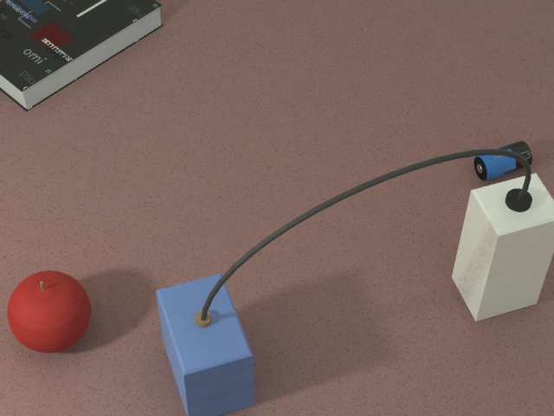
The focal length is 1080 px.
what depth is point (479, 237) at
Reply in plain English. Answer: That's 34.7 inches.
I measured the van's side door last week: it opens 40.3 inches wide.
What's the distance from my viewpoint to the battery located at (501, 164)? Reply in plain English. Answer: Roughly 40.4 inches from the viewpoint.
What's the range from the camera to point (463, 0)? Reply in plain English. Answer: Depth: 47.7 inches.
